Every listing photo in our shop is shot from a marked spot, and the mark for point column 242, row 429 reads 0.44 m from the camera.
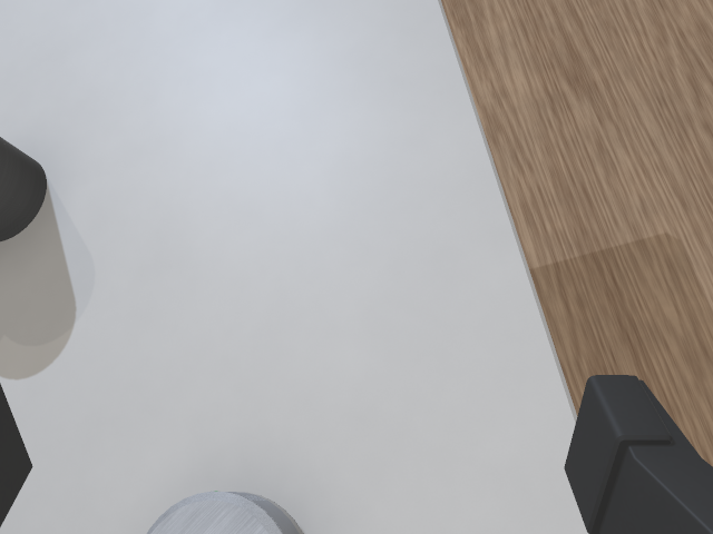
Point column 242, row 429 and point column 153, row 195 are 0.22 m apart.
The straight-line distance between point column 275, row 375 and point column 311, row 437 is 0.05 m.
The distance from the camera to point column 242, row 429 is 0.44 m.
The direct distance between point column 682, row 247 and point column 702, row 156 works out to 0.24 m.
